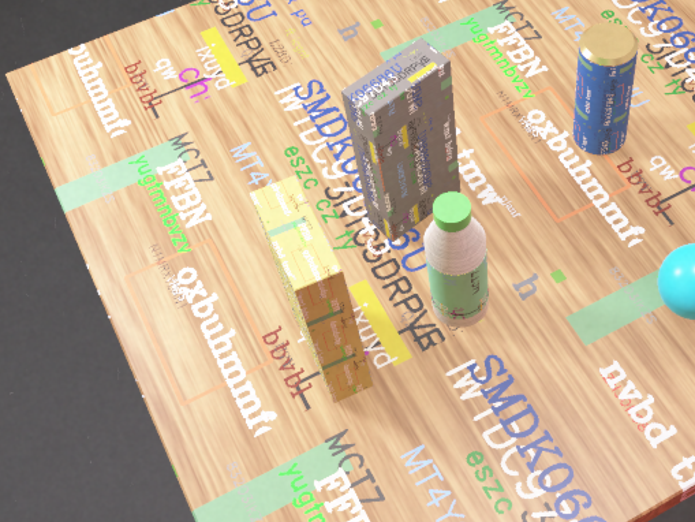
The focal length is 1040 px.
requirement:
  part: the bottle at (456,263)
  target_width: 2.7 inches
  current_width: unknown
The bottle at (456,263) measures 1.9 inches across.
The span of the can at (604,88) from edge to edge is 2 inches.
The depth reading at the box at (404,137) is 34.4 inches.
